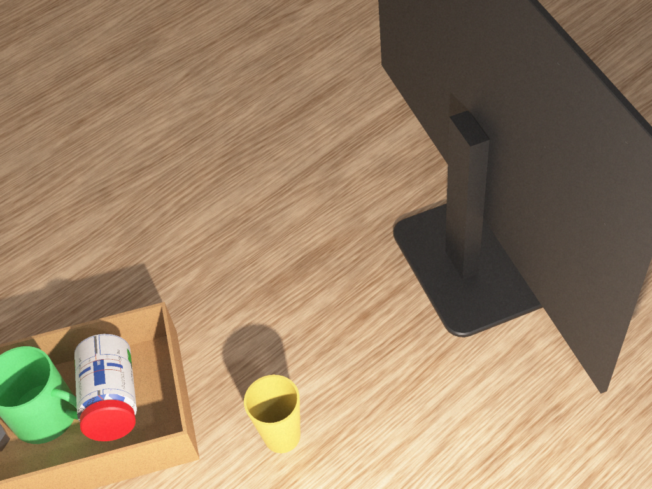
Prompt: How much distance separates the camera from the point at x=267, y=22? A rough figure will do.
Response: 1.66 metres

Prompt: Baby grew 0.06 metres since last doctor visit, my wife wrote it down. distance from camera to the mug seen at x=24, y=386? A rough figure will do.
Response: 1.2 metres

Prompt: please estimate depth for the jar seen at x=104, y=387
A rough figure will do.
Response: 1.08 metres

